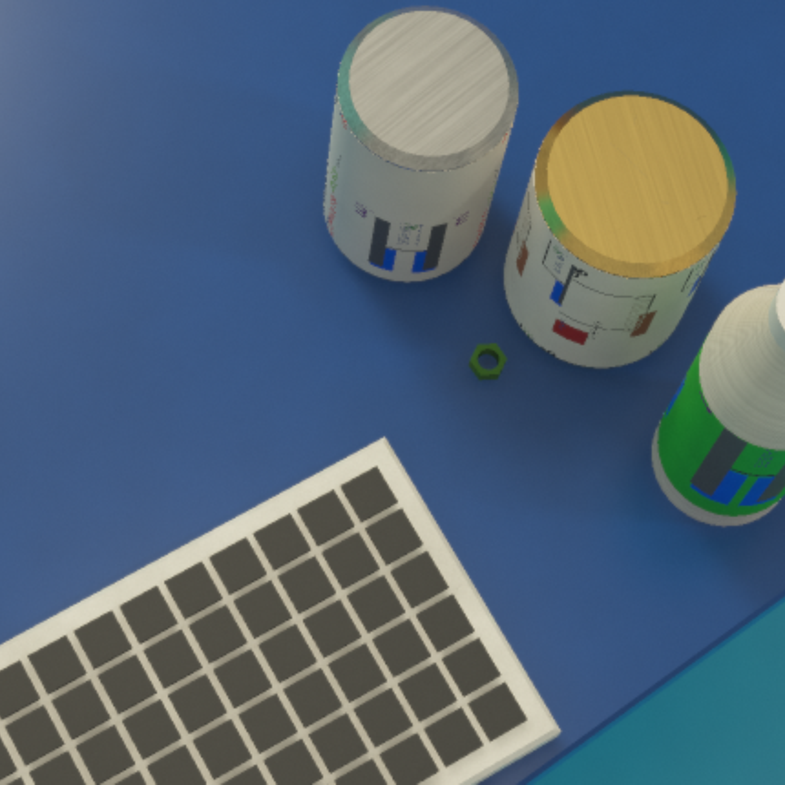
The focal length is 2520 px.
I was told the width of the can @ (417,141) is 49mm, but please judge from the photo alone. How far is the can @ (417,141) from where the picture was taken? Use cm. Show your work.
Physical span ≈ 6.4 cm
Endpoints: (333, 123), (501, 165)
Apparent span = √((501 − 333)² + (165 − 123)²) = 173 px
Depth = focal length × physical span ÷ apparent span = 2520 × 6.4 ÷ 173 = 93.2 cm
